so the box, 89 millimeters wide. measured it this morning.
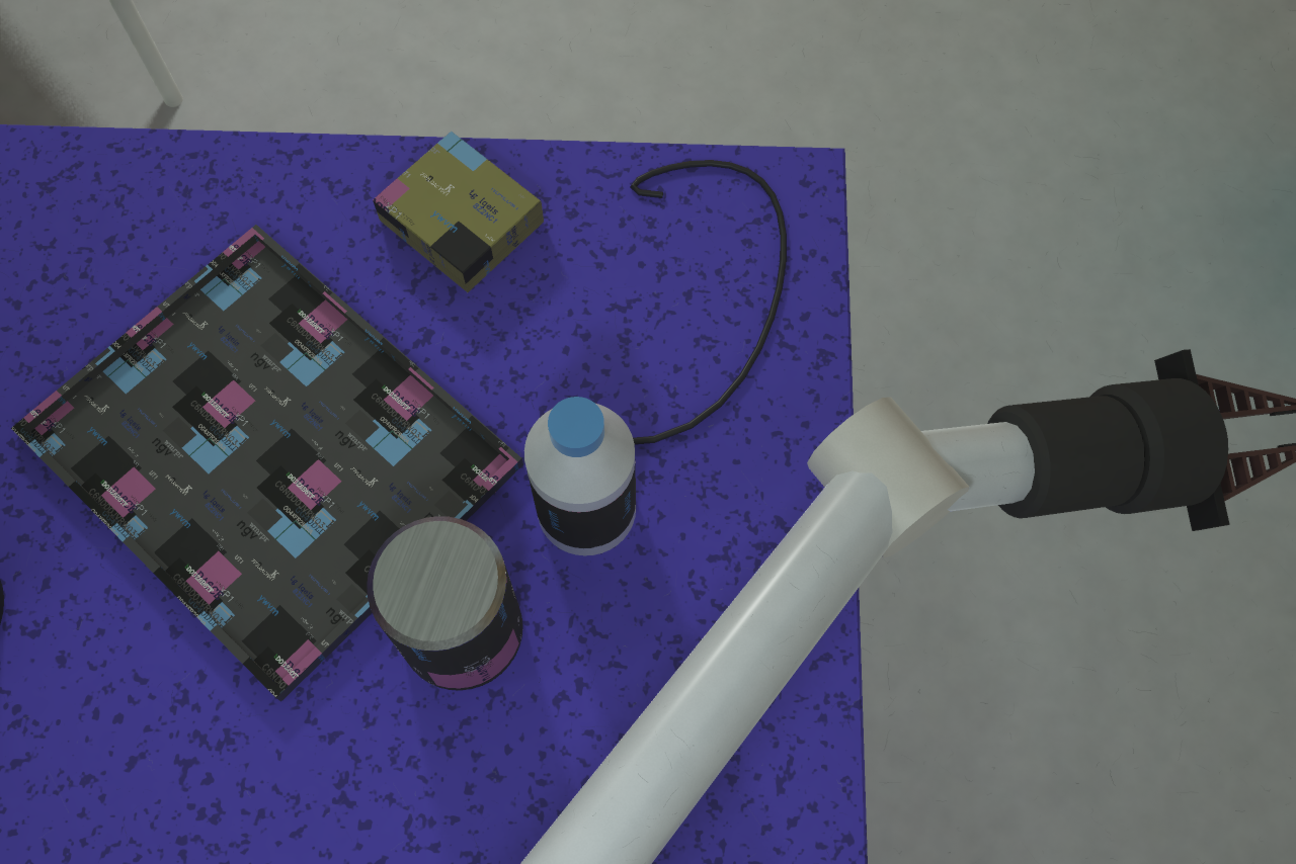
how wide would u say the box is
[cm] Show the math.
Physical size = 8.9 cm (your figure)
No estimate is needed, so the answer is 8.9 cm.
